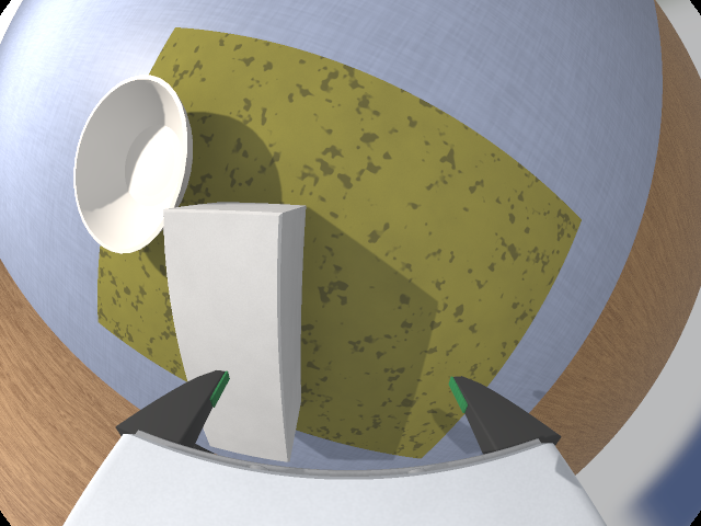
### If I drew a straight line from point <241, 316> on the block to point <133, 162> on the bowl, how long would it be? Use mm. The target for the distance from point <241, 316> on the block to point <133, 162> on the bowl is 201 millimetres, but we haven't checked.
Approx. 160 millimetres.

